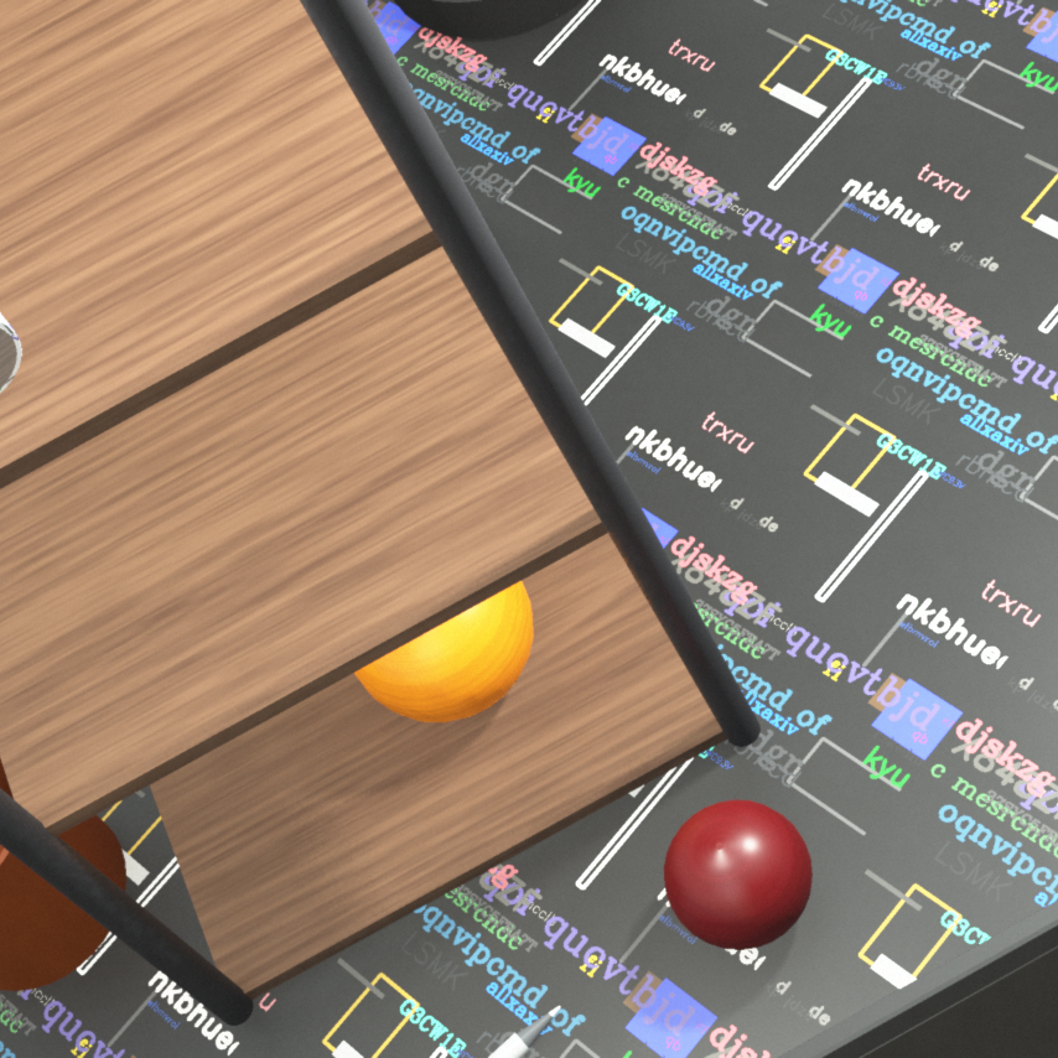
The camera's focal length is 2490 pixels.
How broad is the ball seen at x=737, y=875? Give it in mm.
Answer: 55
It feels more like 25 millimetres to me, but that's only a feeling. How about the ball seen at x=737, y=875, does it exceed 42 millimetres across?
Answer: Yes
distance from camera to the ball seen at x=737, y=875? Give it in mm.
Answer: 921
